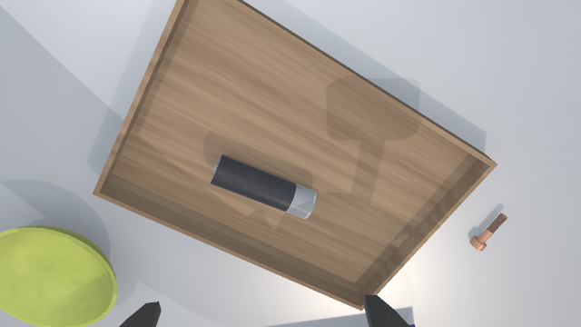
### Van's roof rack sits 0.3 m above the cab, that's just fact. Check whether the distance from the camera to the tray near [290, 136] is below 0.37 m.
Yep.

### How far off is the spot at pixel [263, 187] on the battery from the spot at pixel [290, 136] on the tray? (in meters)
0.04 m.

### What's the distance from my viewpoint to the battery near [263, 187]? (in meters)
0.25 m.

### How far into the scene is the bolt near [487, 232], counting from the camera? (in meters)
0.29 m.

